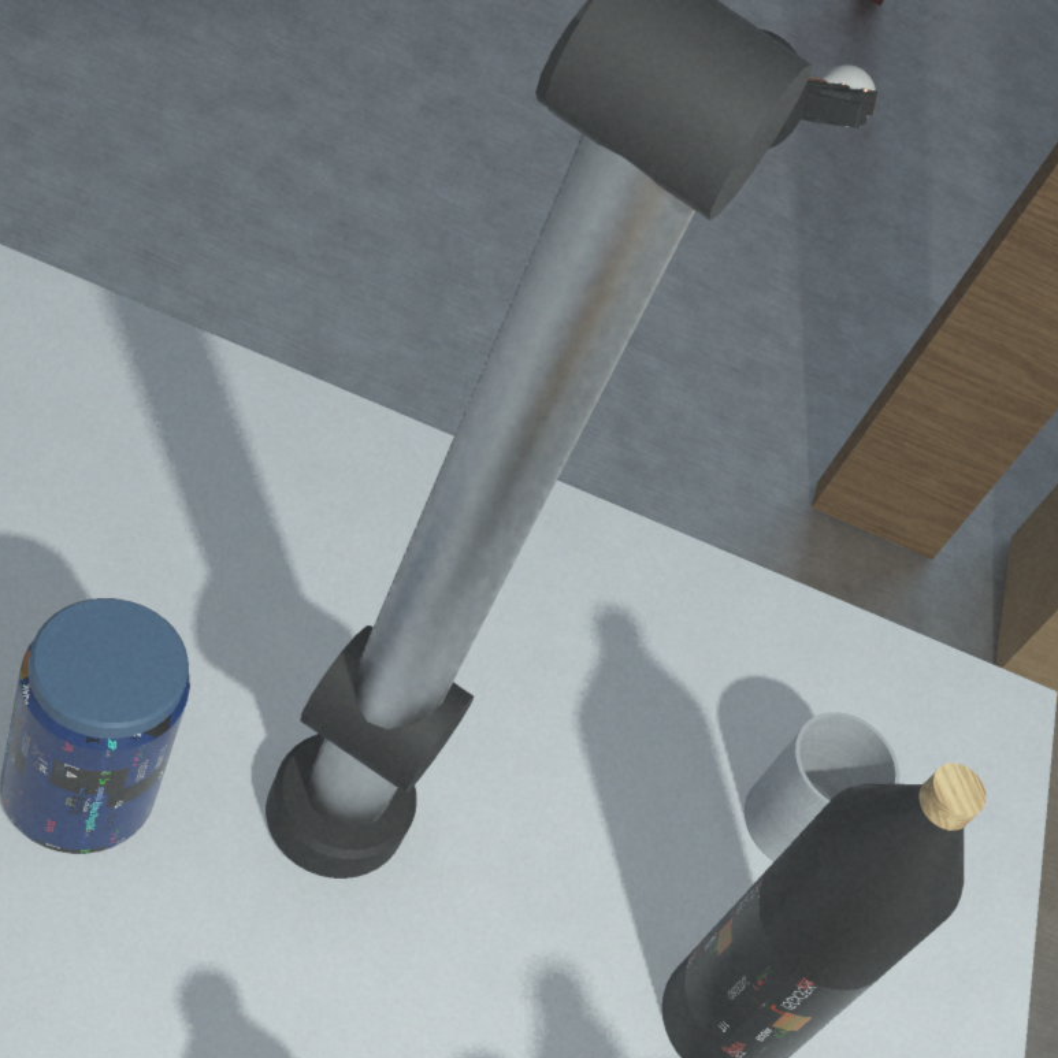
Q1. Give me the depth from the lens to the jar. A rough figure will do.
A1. 94 cm

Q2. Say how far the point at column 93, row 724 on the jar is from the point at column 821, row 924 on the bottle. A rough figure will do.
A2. 39 cm

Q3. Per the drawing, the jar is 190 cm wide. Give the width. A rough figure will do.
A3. That 190 cm doesn't fit this picture. I'd estimate 8 cm.

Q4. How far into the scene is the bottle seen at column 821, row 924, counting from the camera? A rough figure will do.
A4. 97 cm

